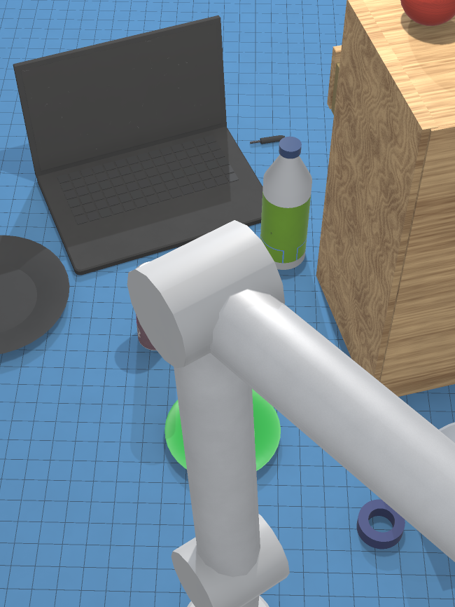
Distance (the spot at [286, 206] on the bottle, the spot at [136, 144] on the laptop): 35 cm
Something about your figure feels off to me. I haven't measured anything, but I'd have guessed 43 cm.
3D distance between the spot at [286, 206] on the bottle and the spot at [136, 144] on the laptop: 35 cm
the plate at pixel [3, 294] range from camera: 155 cm
